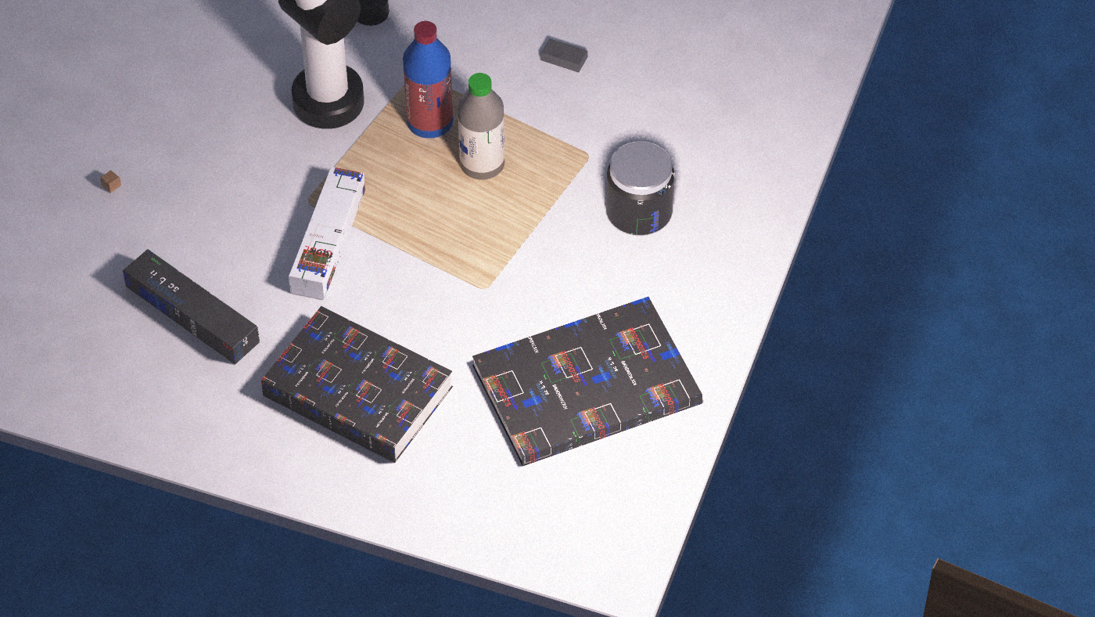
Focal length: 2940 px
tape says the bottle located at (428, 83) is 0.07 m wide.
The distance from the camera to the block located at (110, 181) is 4.48 m.
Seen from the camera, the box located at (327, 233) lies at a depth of 4.39 m.
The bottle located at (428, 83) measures 0.07 m across.
